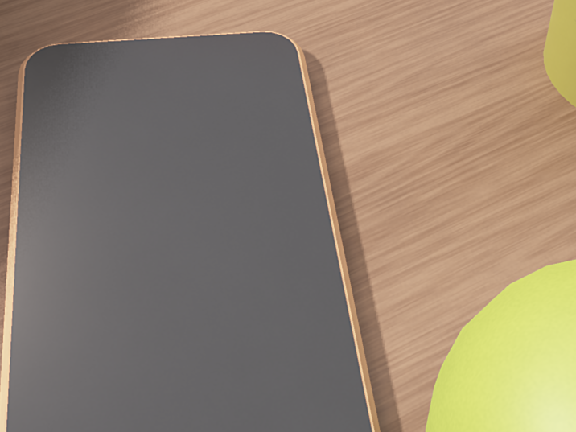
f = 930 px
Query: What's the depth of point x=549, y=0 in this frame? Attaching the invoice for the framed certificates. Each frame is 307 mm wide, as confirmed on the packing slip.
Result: 288 mm
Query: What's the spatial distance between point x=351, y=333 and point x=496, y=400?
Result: 60 mm
